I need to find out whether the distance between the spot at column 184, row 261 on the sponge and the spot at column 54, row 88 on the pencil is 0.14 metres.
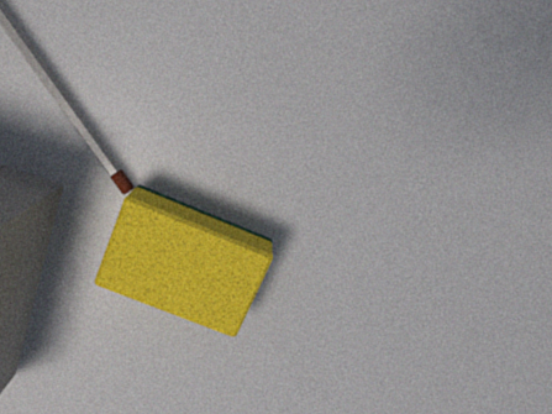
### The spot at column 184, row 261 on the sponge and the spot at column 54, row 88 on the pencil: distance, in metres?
0.121

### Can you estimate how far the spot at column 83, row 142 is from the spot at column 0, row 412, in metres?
0.204

